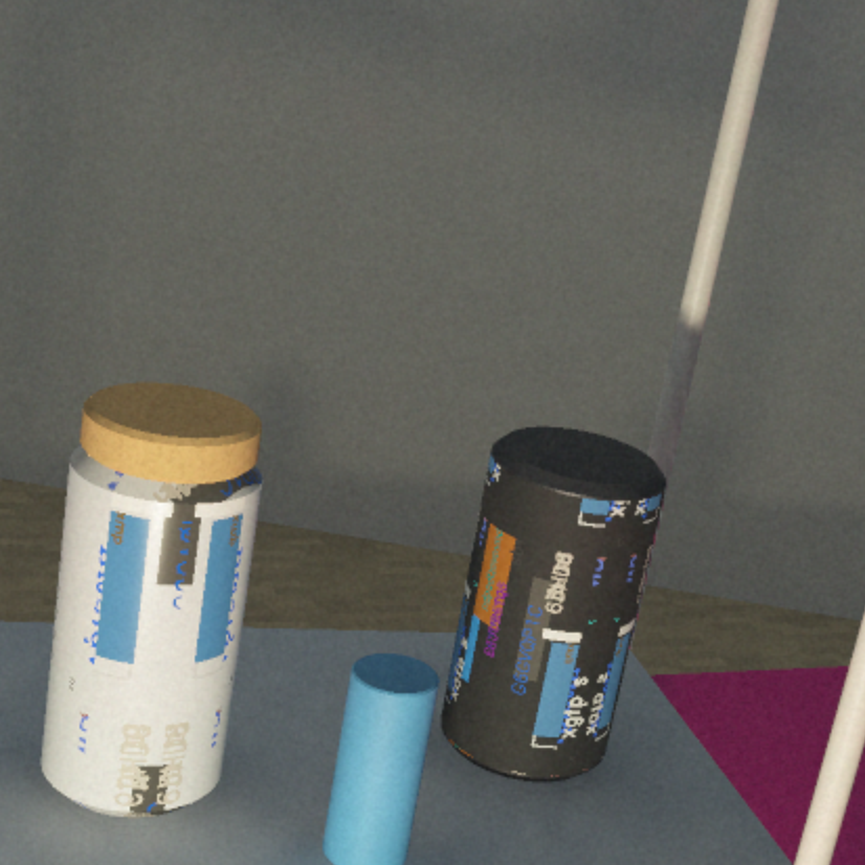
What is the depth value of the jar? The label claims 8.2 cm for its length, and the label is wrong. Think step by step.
Real span ≈ 14.2 cm
Opposite edges: (131, 815), (174, 384)
Span in the image = √((174 − 131)² + (815 − 384)²) = 433 px
Focal length ≈ 1570 px
Depth = focal length × real span ÷ span in the image = 1570 × 14.2 ÷ 433 = 51.5 cm
